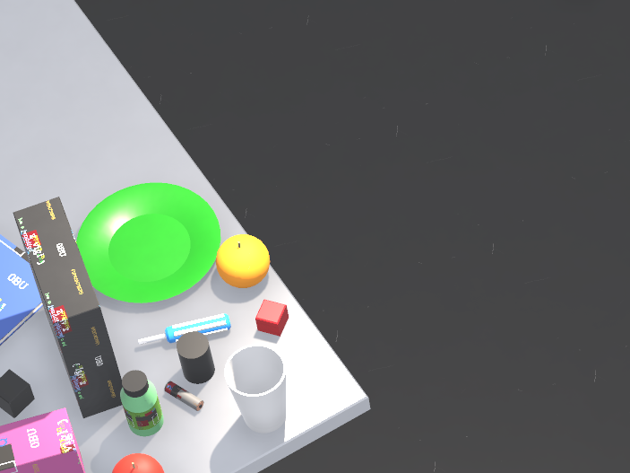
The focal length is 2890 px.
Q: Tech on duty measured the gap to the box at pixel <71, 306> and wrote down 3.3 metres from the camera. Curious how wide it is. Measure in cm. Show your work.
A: Depth ≈ 330.0 cm (from the question)
Edge pixels: (46, 316), (96, 298)
Size in pixels = √((96 - 46)² + (316 - 298)²) = 53 px
Physical size = depth × size in pixels / focal length = 330.0 × 53 / 2890 = 6.1 cm
